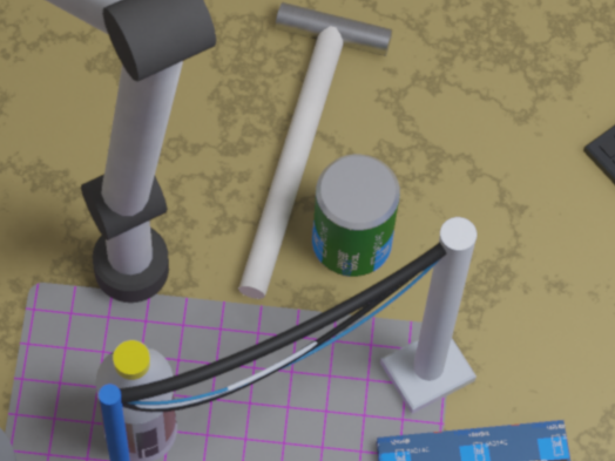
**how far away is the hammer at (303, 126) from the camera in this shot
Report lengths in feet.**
6.5 ft.

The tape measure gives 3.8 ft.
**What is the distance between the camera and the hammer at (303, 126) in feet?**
3.8 ft.

